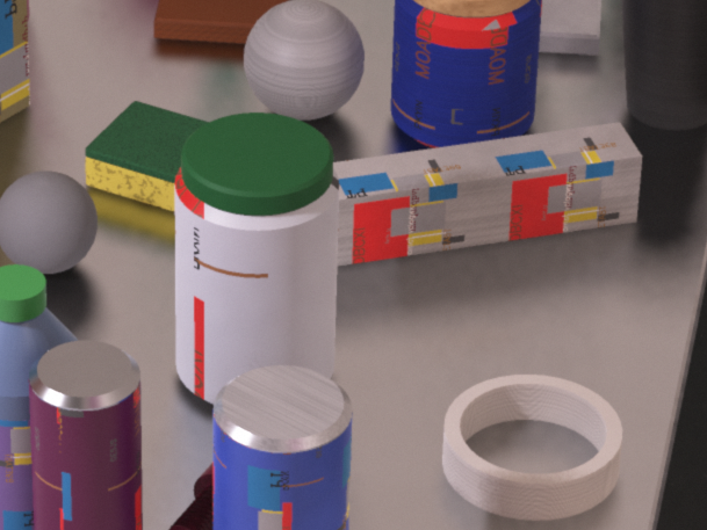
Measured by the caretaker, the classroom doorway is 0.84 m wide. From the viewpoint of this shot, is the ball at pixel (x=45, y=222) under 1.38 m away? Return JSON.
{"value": false}
